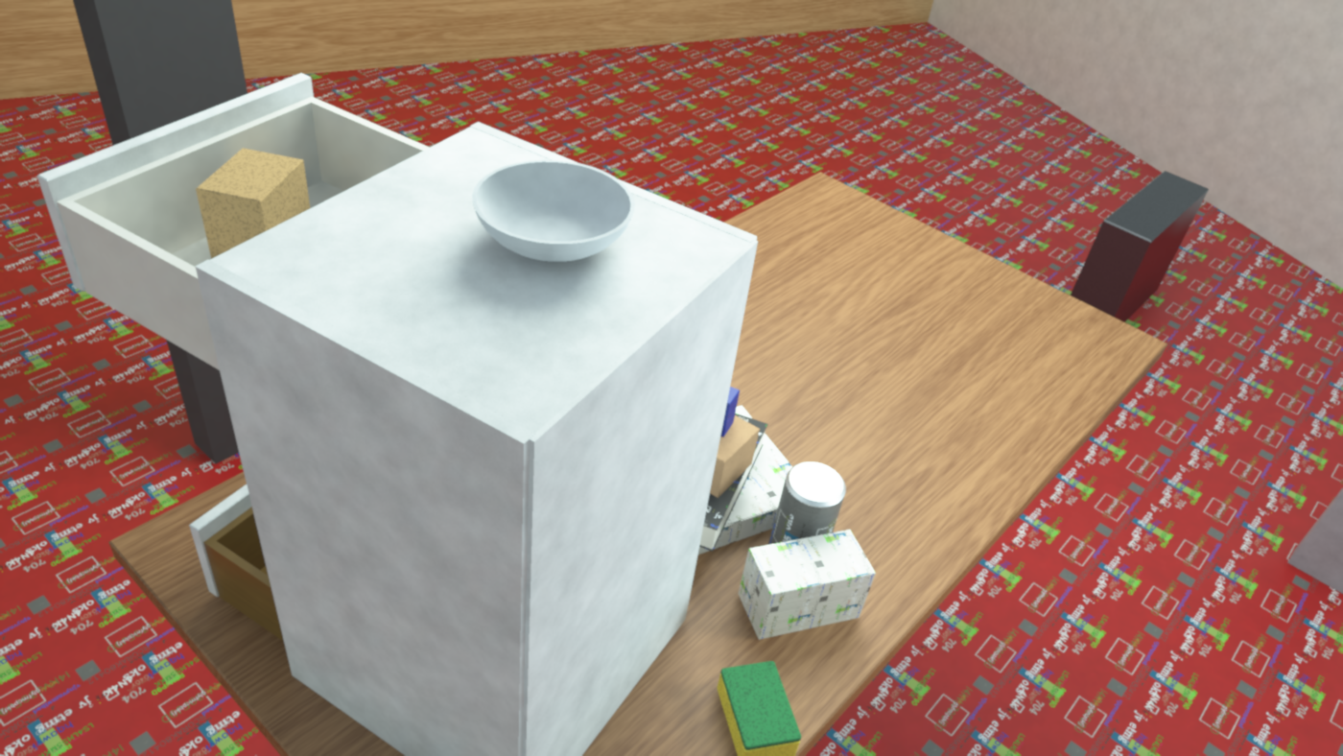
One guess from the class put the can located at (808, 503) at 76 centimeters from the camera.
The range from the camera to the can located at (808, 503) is 106.4 centimeters.
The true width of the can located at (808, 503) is 6.3 centimeters.
